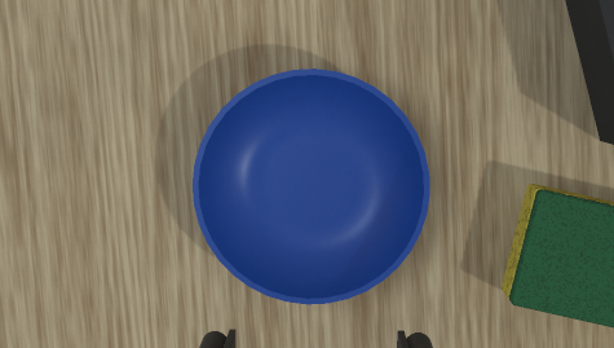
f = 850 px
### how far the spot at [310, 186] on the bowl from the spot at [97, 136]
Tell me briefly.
Roughly 11.4 centimeters in a straight line.

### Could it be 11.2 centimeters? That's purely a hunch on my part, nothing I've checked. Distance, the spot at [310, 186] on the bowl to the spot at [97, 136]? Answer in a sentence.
I'd say 11.4 centimeters.

